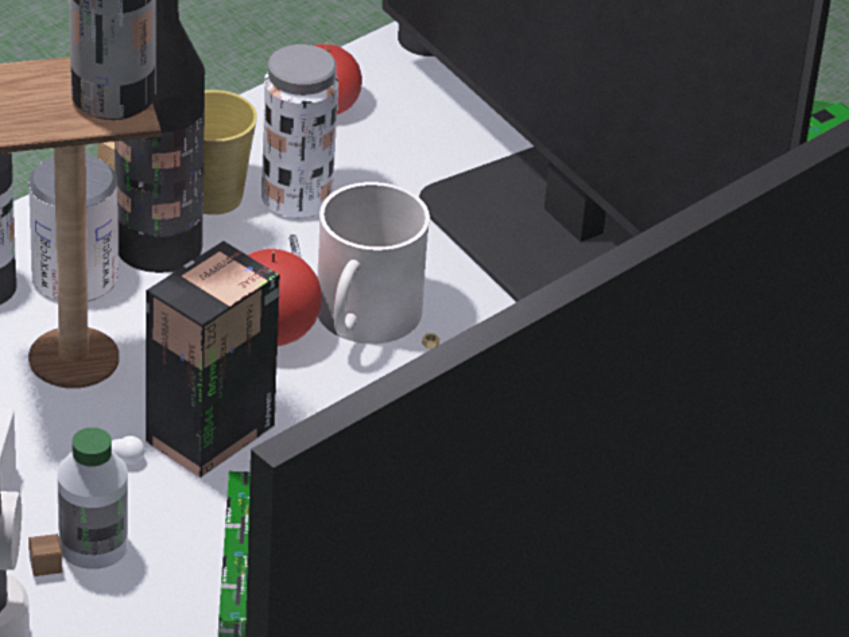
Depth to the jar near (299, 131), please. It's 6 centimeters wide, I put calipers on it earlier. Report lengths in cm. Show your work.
True size = 6.0 cm (your figure)
Edges: (263, 130), (334, 132)
Size in the image = √((334 - 263)² + (132 - 130)²) = 71 px
Focal length ≈ 3070 px
Distance from the camera = focal length × true size / size in the image = 3070 × 6.0 / 71 = 259.4 cm
